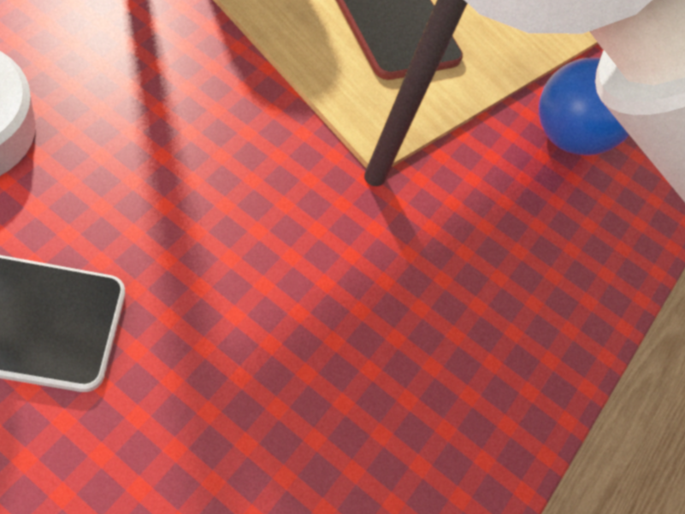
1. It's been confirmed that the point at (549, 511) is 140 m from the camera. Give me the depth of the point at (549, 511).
I think there's been a mix-up: it looks like 143 cm, not 140 m.
